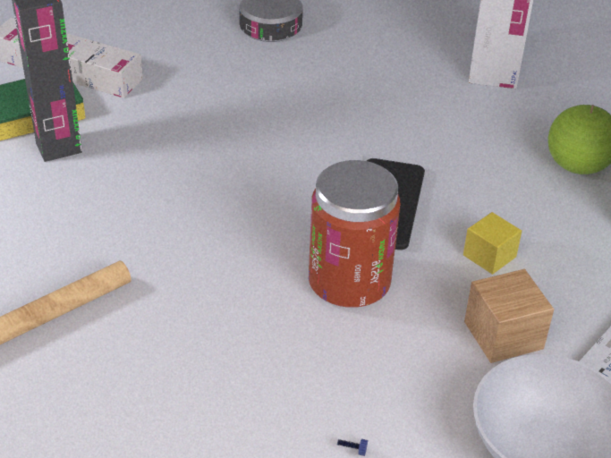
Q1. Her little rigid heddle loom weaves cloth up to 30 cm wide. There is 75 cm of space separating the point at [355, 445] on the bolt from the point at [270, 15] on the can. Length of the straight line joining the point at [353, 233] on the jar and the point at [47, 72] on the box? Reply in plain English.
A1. I get 44.3 cm.

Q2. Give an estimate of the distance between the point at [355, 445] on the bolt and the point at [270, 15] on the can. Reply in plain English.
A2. I get 75 cm.

